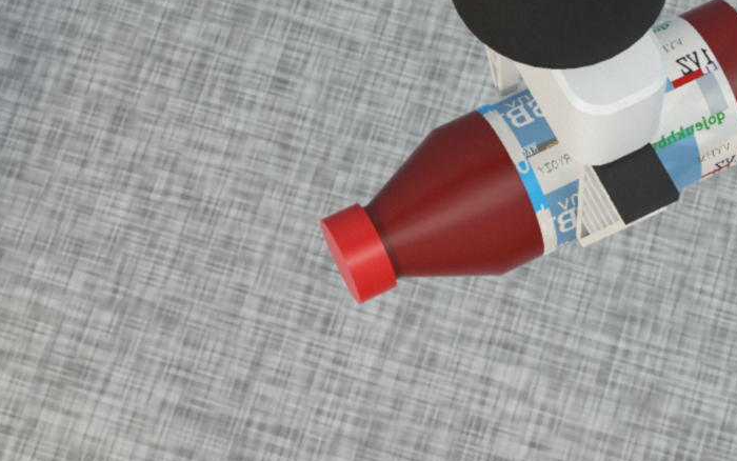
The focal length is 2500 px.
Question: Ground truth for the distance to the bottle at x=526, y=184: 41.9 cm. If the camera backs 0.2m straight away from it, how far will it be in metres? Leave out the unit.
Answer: 0.619

